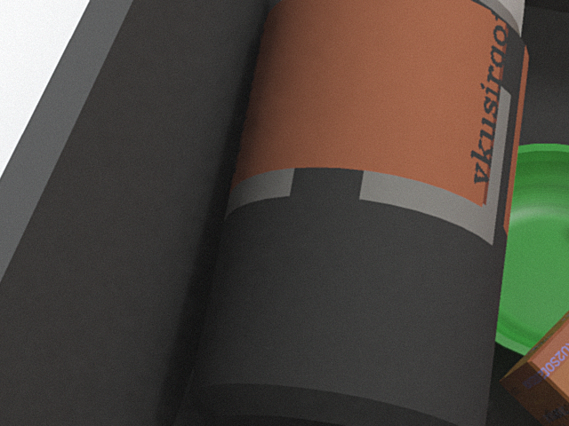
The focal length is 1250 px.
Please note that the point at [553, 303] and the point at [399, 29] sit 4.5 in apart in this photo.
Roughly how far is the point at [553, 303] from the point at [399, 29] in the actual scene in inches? 4.5 in
